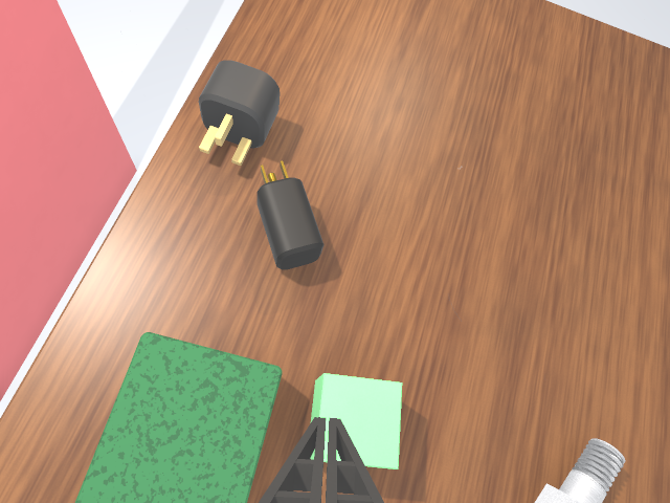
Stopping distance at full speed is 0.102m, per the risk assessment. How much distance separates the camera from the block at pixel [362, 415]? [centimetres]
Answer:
Relative to the camera, the block at pixel [362, 415] sits at a depth of 23.2 centimetres.
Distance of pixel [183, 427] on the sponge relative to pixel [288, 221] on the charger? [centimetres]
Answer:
In the real scene, pixel [288, 221] on the charger and pixel [183, 427] on the sponge are separated by 12 centimetres, point to point.
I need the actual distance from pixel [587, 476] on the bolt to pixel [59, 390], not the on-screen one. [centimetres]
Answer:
Measured point to point, pixel [587, 476] on the bolt and pixel [59, 390] are 28.8 centimetres apart.
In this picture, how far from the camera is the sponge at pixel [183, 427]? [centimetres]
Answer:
Measured from the camera, the sponge at pixel [183, 427] is 22.5 centimetres away.
